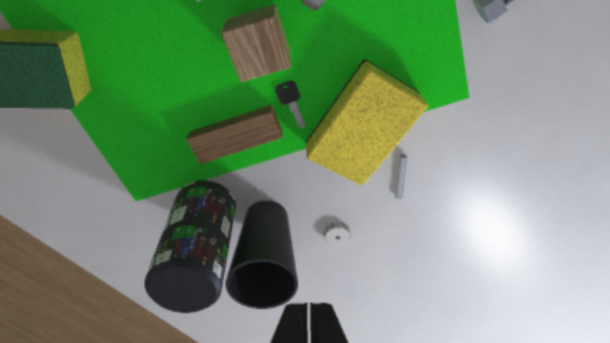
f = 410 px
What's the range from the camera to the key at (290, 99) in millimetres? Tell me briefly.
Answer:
395 mm.
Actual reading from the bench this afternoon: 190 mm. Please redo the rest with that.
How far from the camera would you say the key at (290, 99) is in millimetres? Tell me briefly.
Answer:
You said it's 190 mm.
